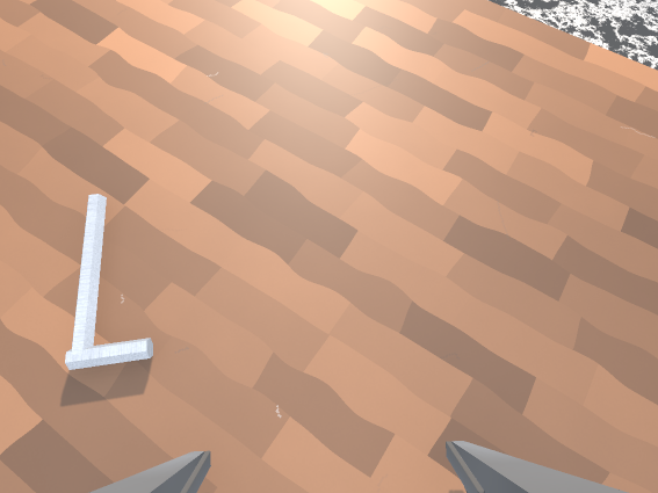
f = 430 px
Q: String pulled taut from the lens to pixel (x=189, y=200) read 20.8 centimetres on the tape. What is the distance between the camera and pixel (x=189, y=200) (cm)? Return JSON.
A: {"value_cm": 20.8}
